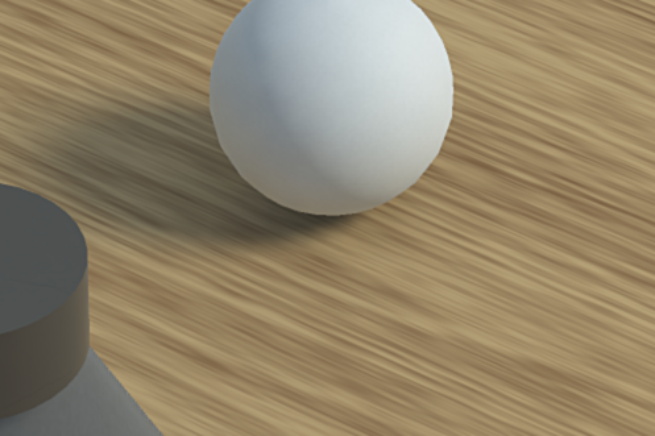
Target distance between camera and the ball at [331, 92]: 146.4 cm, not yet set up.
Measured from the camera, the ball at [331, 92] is 61.3 cm away.
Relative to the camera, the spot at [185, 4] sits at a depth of 69.2 cm.
